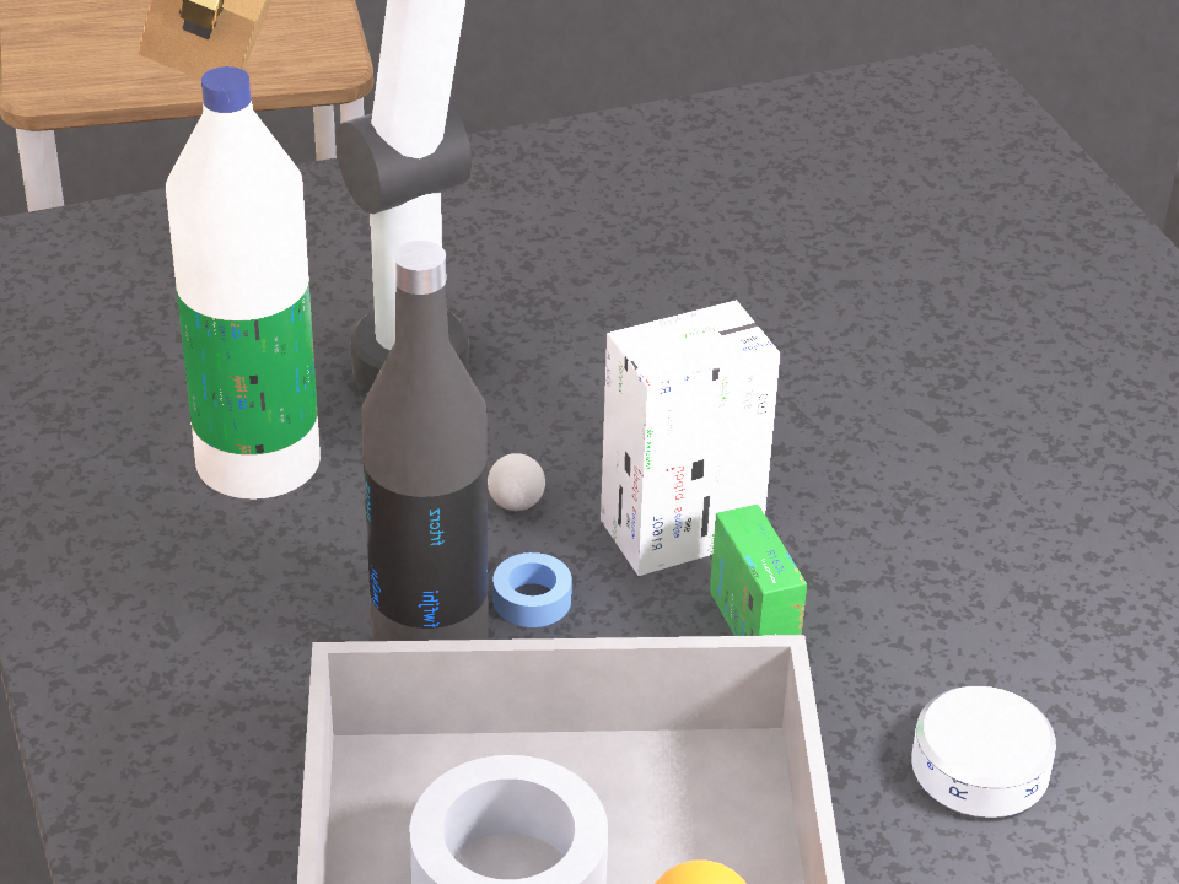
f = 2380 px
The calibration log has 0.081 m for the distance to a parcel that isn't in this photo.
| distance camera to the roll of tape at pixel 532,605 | 1.55 m |
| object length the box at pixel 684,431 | 0.18 m |
